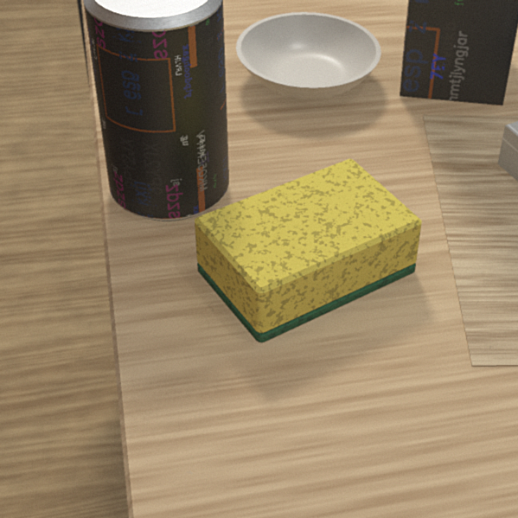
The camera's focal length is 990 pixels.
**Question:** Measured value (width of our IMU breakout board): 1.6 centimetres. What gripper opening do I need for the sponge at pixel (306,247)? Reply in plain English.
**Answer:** Something like 6.9 centimetres.

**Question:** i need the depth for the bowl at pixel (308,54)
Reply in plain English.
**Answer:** Its depth is about 66 centimetres.

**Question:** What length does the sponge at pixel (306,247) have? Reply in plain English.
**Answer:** Approximately 10.4 centimetres.

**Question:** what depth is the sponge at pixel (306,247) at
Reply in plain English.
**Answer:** Depth: 47 centimetres.

